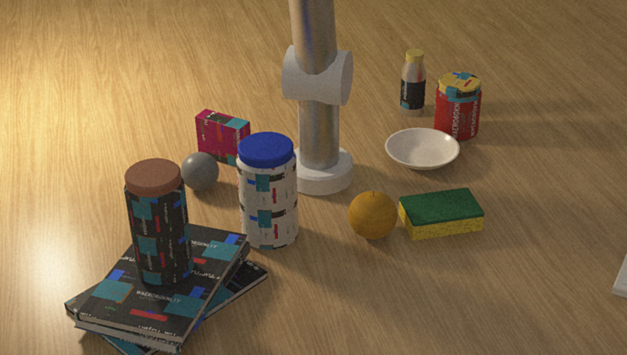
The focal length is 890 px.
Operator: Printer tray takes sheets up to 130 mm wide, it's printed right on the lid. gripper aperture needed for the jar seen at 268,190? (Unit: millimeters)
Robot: 78 mm
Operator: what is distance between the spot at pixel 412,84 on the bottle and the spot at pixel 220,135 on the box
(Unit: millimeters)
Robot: 347 mm
